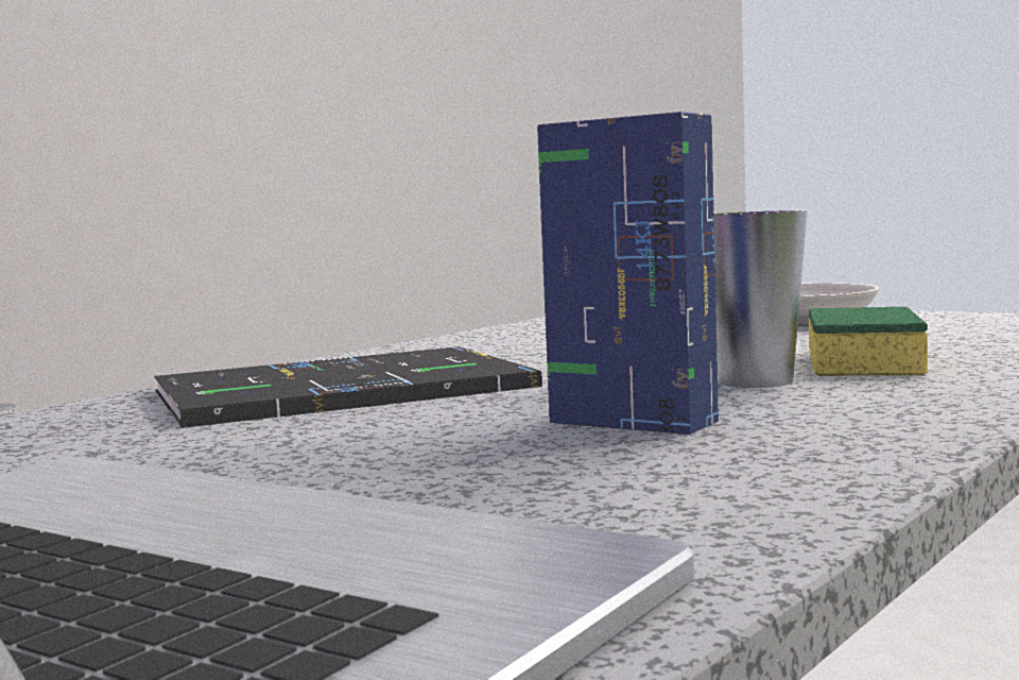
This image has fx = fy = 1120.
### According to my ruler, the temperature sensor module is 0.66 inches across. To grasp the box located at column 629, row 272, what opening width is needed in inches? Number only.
3.8

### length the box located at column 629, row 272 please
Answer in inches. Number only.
6.7

